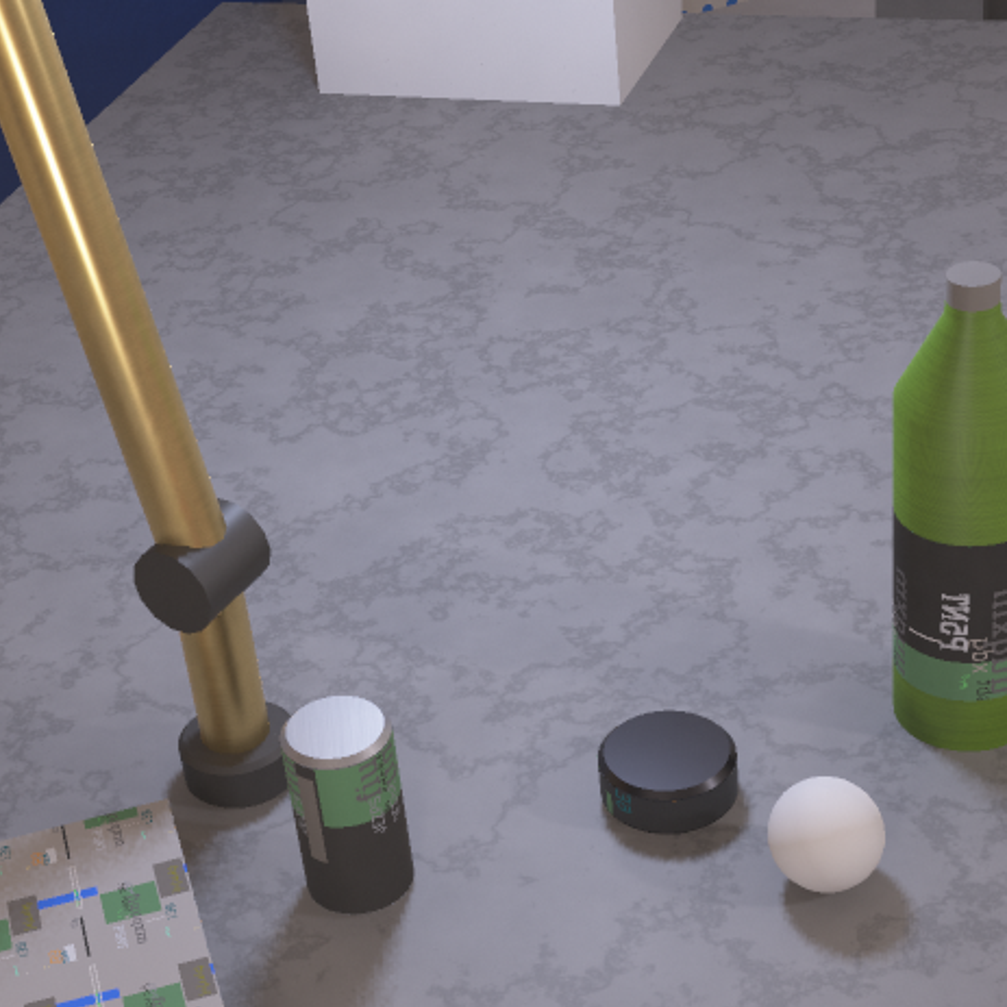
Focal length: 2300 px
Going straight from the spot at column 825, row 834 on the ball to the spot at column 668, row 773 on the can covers 0.12 meters.
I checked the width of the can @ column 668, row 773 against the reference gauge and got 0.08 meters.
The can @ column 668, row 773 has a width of 0.08 meters.
